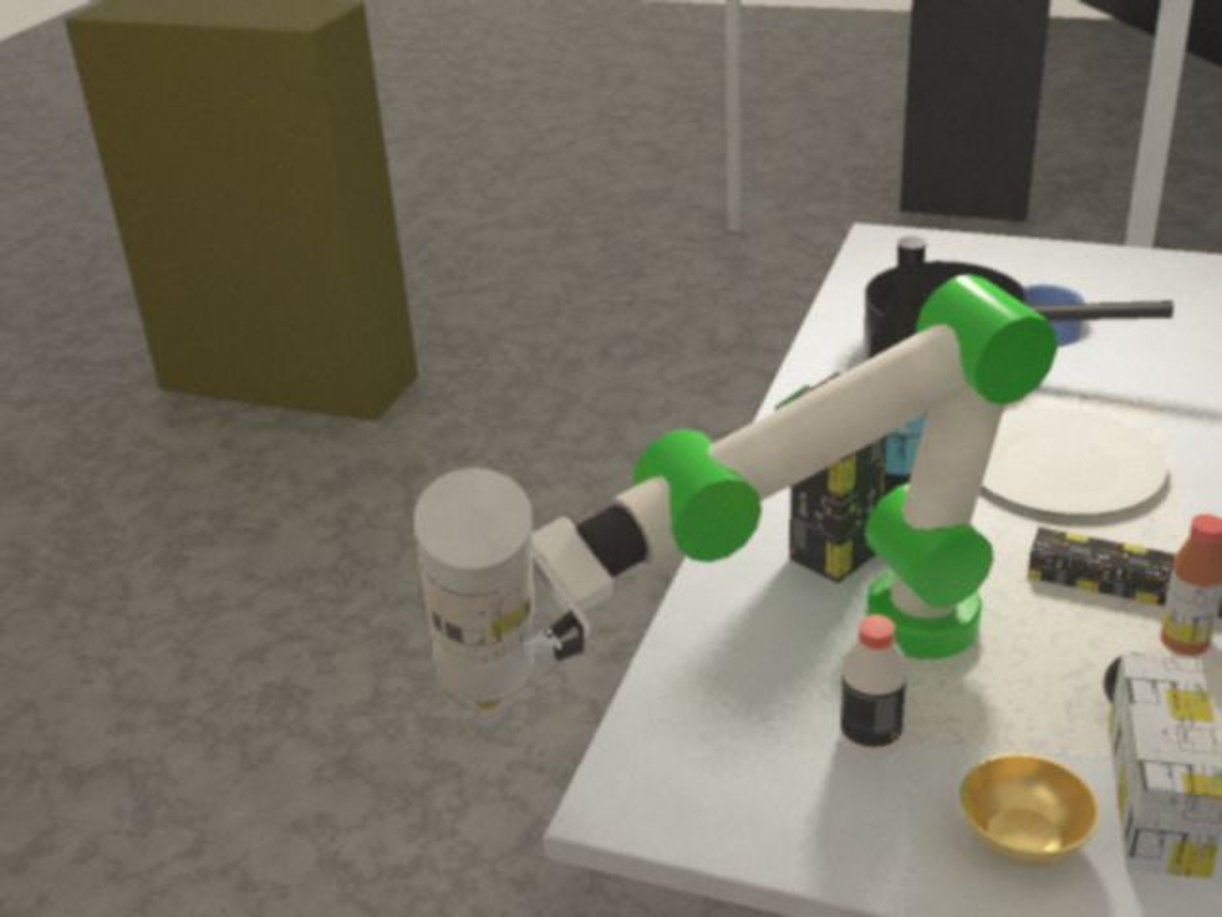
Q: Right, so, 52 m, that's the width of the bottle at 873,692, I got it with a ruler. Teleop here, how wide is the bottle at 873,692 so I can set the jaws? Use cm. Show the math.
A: 52 m can't be right, so I'll go by the picture.
Depth ≈ 123.3 cm
Opposite edges: (843, 686), (904, 689)
Apparent span = √((904 − 843)² + (689 − 686)²) = 61 px
Focal length ≈ 1430 px
Physical span = depth × apparent span / focal length = 123.3 × 61 / 1430 = 5.3 cm
